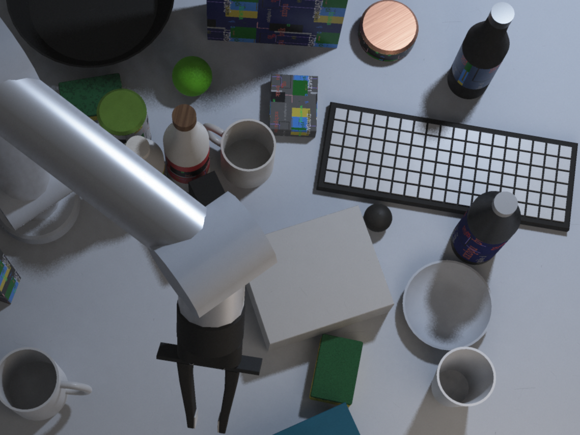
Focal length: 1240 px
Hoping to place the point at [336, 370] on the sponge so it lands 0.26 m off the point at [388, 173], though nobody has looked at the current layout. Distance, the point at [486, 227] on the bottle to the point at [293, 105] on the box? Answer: roughly 0.34 m
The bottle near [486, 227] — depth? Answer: Approximately 1.58 m.
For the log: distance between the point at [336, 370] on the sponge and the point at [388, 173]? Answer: It's about 0.29 m.
